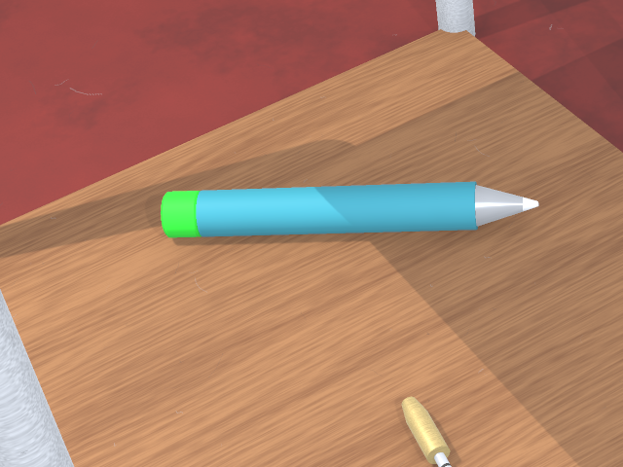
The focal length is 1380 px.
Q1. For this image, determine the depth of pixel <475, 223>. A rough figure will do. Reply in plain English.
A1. 0.5 meters.

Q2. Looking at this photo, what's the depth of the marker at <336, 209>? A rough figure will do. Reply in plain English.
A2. That's 0.51 meters.

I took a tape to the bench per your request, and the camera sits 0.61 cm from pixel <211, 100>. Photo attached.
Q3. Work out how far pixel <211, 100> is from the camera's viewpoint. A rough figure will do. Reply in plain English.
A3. That 0.61 cm doesn't fit this picture. I'd estimate 0.61 meters.

